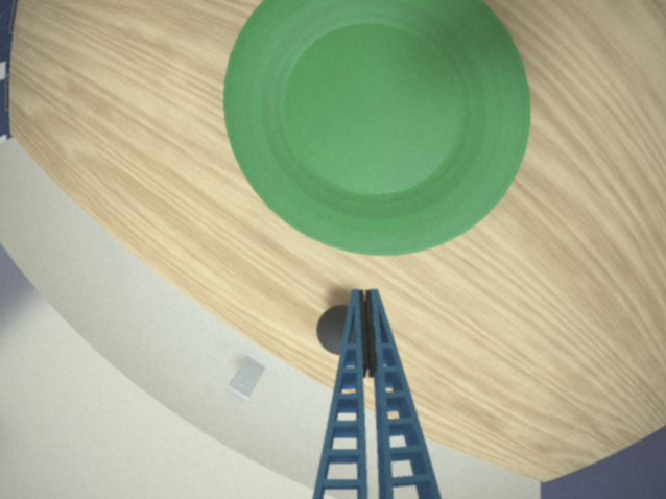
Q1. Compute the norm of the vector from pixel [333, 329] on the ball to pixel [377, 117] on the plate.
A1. 20.6 centimetres.

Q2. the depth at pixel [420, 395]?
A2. 41.7 centimetres.

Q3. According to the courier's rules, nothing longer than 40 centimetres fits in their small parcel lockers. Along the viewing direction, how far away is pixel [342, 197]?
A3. 28.6 centimetres.

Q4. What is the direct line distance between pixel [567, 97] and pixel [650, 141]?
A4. 9.7 centimetres.

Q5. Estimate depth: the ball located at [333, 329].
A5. 31.9 centimetres.

